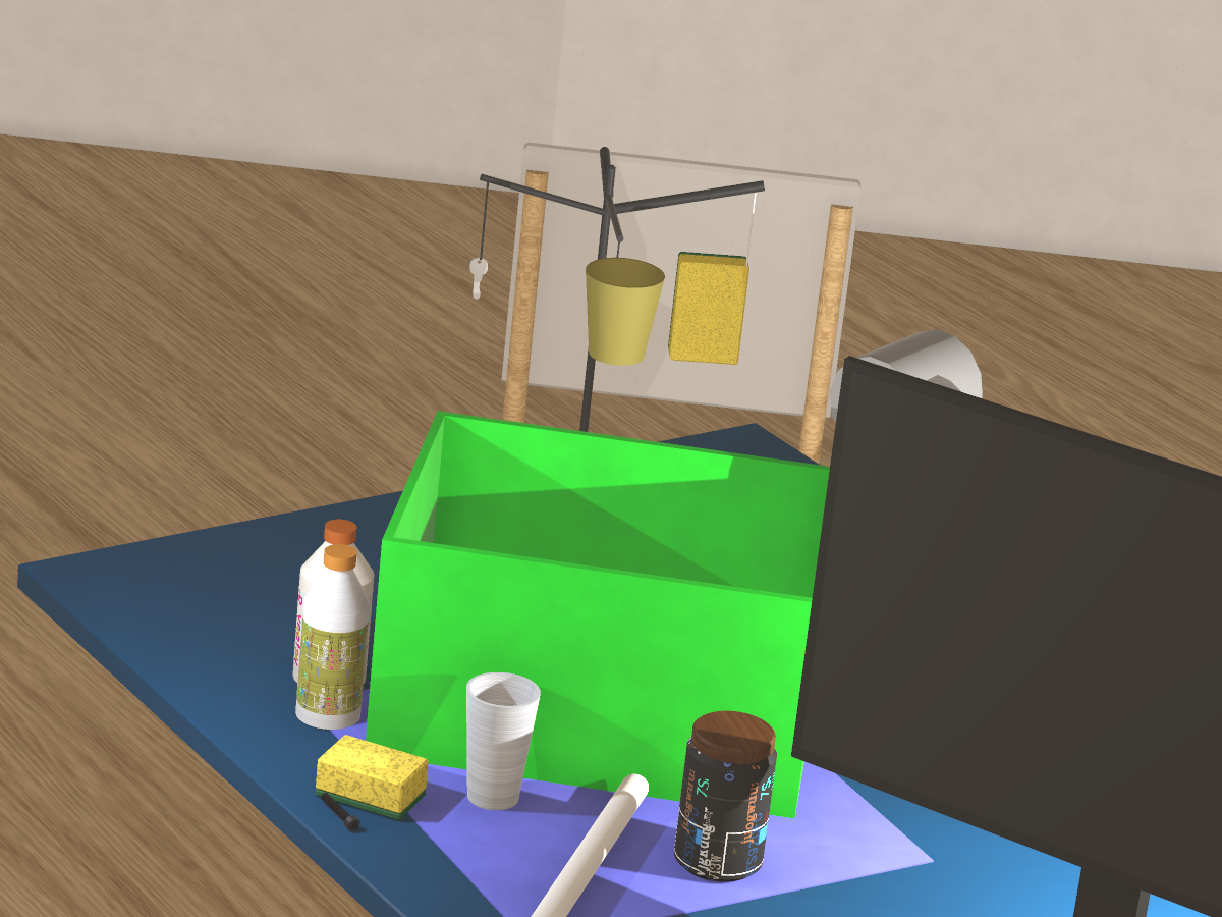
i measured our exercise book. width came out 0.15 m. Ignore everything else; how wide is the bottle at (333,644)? 0.06 m
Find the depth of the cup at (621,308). 3.73 m
